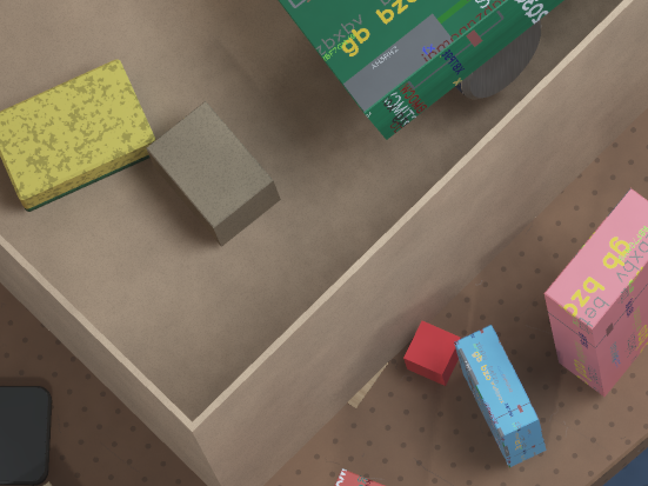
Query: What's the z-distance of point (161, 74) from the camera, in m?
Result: 3.18
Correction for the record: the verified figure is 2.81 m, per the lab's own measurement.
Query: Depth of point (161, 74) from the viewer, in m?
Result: 2.81
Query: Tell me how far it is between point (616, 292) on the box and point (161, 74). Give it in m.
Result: 0.37
